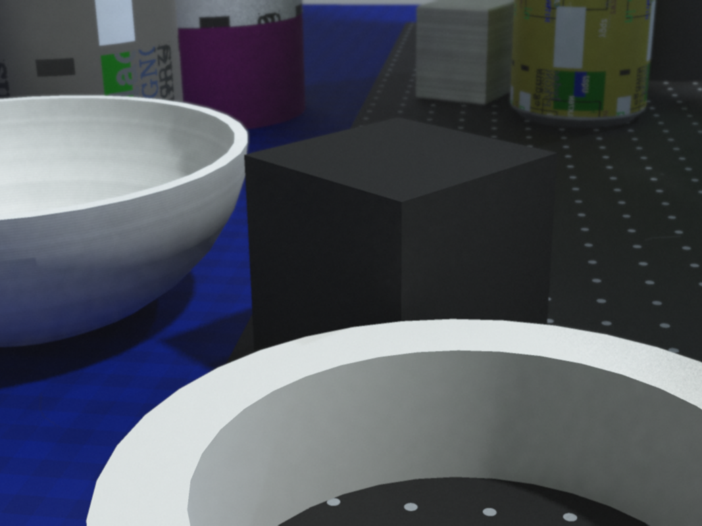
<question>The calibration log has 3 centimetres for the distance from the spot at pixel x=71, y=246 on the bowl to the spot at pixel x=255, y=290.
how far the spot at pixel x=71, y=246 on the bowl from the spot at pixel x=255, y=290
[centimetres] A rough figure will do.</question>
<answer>3 centimetres, going by the figure you gave.</answer>
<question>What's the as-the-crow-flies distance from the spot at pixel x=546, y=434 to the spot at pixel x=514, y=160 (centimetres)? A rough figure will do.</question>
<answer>It comes to 4 centimetres.</answer>
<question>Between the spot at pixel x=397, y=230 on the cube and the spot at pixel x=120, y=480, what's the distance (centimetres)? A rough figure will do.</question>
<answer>I get 5 centimetres.</answer>
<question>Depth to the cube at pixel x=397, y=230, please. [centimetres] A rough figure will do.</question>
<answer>The camera is 14 centimetres from the cube at pixel x=397, y=230.</answer>
